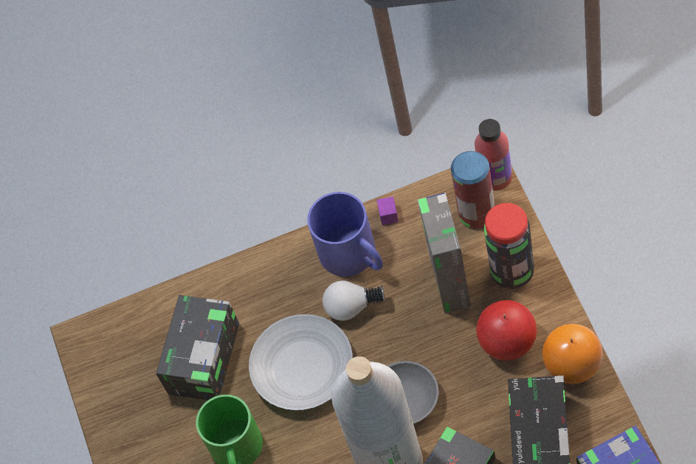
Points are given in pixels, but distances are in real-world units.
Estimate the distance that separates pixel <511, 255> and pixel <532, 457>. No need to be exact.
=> about 0.3 m
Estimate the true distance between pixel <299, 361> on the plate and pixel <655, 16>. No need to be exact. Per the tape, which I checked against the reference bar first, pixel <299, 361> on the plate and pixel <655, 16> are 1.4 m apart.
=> 1.4 m
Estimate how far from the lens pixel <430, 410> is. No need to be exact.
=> about 2.2 m
